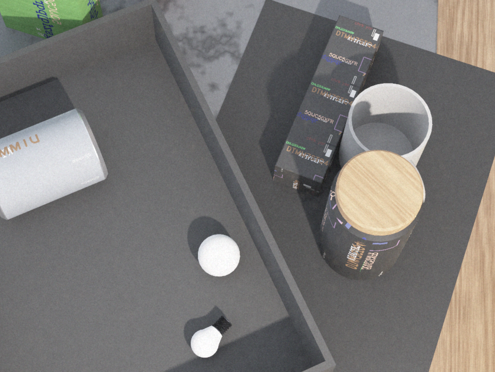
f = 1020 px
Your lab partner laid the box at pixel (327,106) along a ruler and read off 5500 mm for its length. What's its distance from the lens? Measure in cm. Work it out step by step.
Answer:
5500 mm can't be right, so I'll go by the picture.
Real size ≈ 18.4 cm
Opposite edges: (293, 187), (361, 22)
Apparent size = √((361 − 293)² + (187 − 22)²) = 178 px
Depth = focal length × real size / apparent size = 1020 × 18.4 / 178 = 105.4 cm
